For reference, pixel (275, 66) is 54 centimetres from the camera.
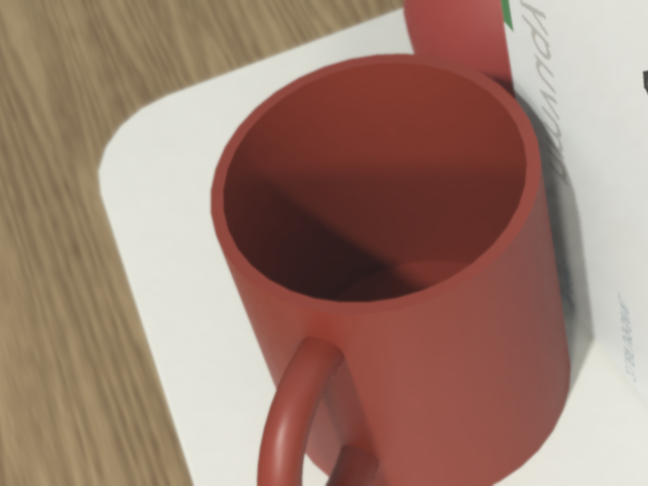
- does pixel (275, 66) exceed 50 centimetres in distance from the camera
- yep
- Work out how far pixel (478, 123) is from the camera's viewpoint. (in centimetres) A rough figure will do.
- That's 42 centimetres.
